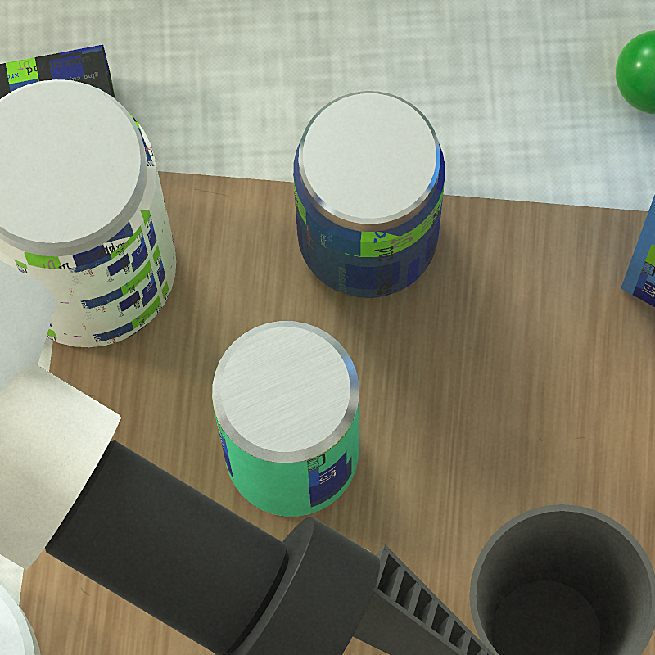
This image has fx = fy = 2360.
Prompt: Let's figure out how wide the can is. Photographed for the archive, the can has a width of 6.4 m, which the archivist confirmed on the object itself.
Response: I think there's been a mix-up: it looks like 6.4 cm, not 6.4 m.

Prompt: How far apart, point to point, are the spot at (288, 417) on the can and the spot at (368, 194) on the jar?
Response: 11.5 cm

